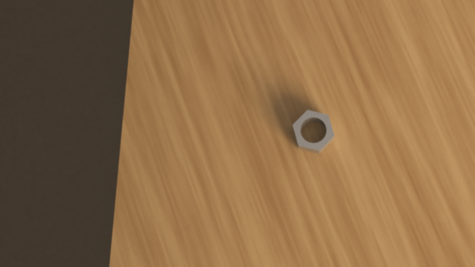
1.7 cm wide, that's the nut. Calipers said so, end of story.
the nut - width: 1.7 cm.
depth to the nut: 38.5 cm.
